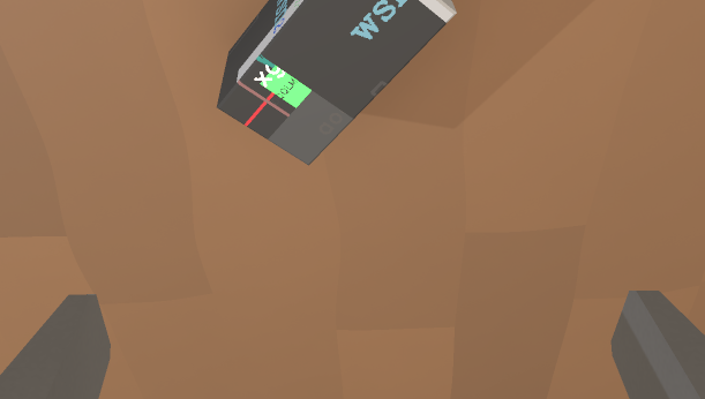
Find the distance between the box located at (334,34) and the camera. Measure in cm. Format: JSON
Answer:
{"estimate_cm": 19}
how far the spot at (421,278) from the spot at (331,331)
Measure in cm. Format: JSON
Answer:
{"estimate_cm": 6}
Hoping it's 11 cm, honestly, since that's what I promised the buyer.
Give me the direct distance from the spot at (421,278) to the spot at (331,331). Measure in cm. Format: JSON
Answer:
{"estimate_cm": 6}
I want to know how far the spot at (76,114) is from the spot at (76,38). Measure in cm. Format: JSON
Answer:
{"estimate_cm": 3}
